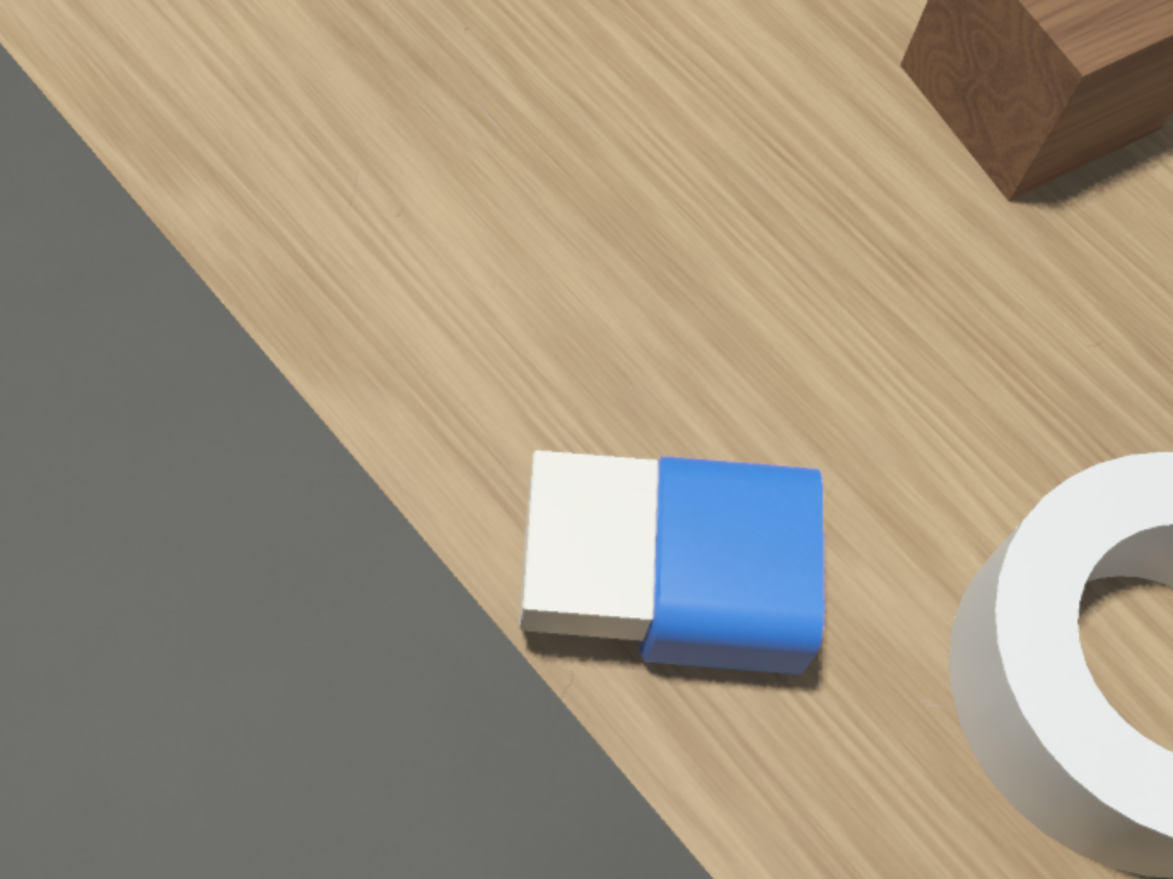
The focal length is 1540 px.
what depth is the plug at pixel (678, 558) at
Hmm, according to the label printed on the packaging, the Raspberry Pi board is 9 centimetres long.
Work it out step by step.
Real size ≈ 3.8 cm
Opposite edges: (525, 548), (823, 572)
Apparent size = √((823 − 525)² + (572 − 548)²) = 299 px
Distance from the camera = focal length × real size / apparent size = 1540 × 3.8 / 299 = 19.6 cm
